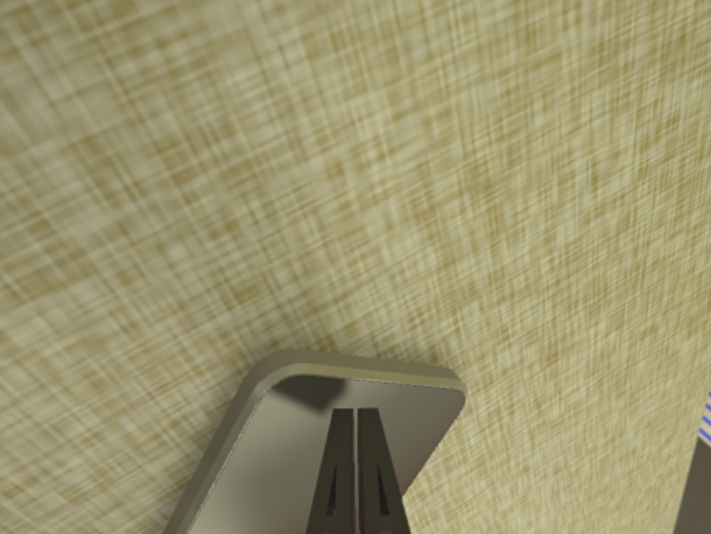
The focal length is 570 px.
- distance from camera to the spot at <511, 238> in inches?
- Estimated at 5.7 in.
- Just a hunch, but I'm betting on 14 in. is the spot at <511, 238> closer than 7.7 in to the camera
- Yes
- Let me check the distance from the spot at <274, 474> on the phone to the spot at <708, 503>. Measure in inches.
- Somewhere around 95.9 in.
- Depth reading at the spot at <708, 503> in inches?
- Looks like 80.9 in.
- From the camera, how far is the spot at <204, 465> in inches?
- Maybe 5.3 in.
